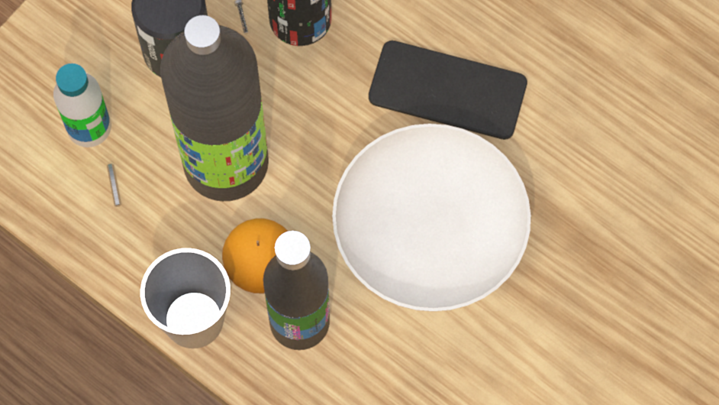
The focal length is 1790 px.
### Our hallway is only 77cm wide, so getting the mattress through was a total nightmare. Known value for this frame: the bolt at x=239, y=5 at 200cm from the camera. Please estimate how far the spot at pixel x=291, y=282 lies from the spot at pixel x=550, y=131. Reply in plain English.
It comes to 41cm.

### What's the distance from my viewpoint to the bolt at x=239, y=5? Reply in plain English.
The camera is 200cm from the bolt at x=239, y=5.

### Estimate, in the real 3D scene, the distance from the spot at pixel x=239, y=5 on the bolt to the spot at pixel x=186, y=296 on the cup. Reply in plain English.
I get 34cm.

